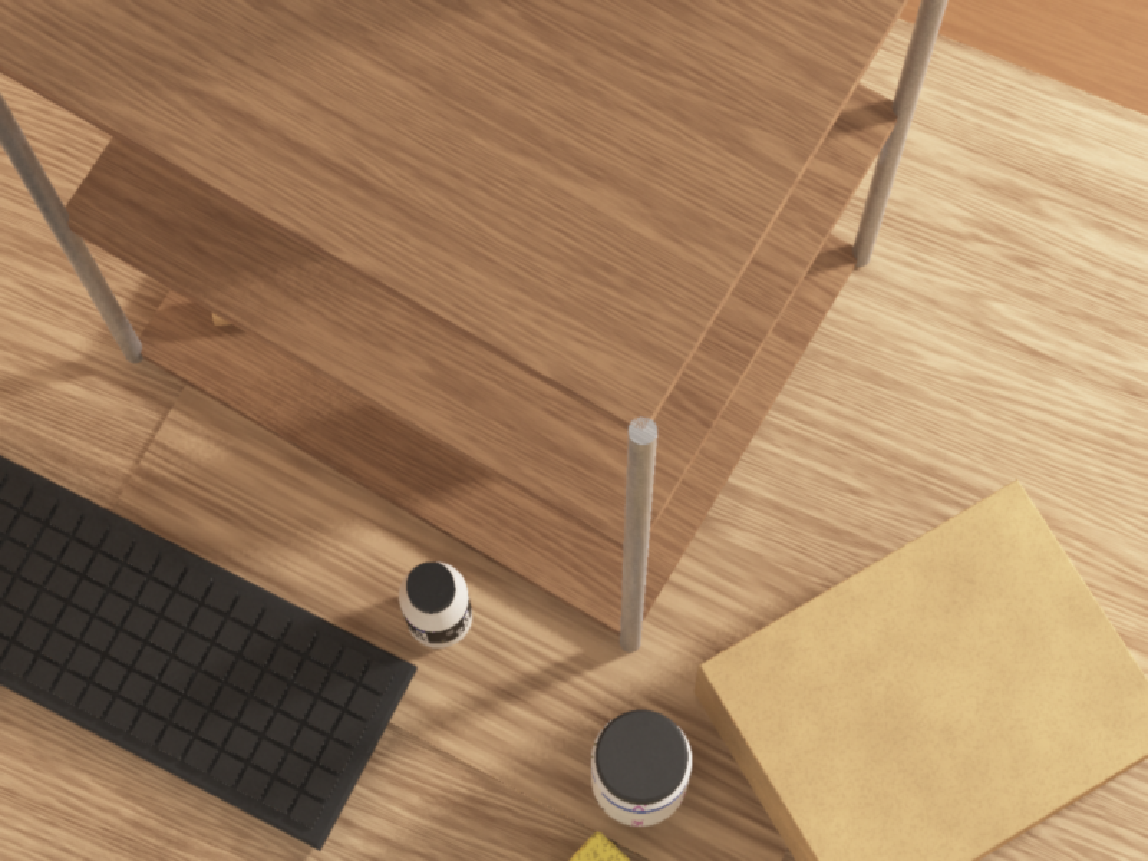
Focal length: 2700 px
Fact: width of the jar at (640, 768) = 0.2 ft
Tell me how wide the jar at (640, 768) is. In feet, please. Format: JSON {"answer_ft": 0.2}
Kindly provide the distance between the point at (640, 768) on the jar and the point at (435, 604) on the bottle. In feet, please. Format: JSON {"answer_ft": 0.5}
